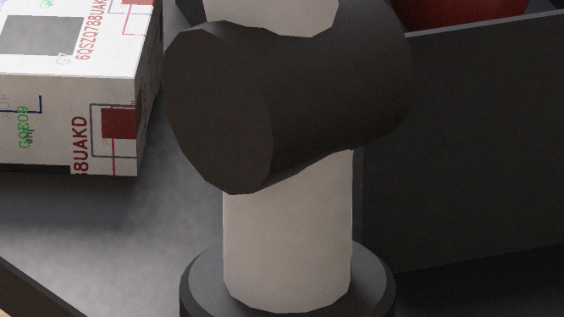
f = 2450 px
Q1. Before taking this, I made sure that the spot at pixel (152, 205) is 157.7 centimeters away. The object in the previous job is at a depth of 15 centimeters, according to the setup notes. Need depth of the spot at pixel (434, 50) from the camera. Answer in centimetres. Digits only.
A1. 143.8

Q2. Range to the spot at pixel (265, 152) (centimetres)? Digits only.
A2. 129.8

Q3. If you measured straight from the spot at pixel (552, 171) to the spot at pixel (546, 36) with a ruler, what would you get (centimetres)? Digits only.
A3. 9.5

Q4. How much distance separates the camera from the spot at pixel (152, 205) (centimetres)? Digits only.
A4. 157.7

